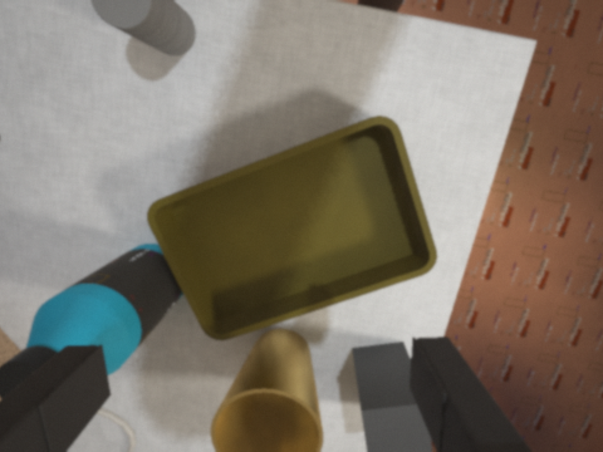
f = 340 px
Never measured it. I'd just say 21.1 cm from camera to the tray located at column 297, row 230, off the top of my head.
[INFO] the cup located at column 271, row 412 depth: 29.9 cm.
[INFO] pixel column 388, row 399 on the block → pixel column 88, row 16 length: 36.5 cm.
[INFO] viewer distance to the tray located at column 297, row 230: 29.4 cm.
